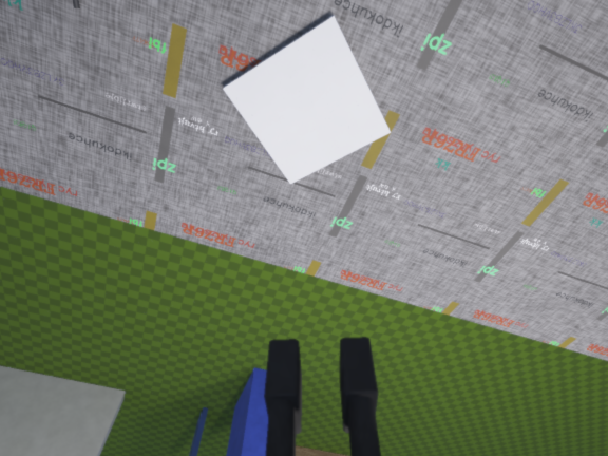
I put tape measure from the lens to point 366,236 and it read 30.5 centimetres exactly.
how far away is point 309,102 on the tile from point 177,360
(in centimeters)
172.6 centimetres.

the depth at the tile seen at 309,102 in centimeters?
23.8 centimetres.

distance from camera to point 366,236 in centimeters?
30.5 centimetres.

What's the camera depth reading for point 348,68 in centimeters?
22.5 centimetres.

